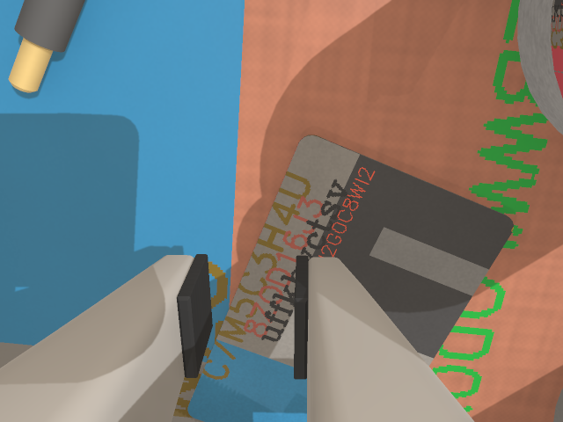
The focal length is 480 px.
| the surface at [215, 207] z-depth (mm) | 114 |
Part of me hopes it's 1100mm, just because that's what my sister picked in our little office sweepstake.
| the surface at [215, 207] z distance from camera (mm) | 114 |
